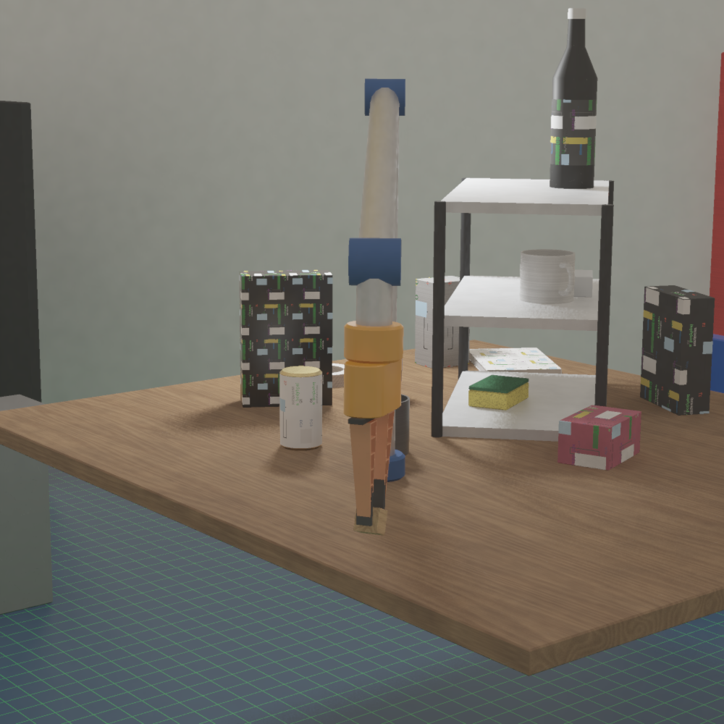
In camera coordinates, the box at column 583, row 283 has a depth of 8.8 ft.
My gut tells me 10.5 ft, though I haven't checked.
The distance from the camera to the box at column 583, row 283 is 8.8 ft.
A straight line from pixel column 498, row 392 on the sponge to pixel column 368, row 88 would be 2.1 ft long.
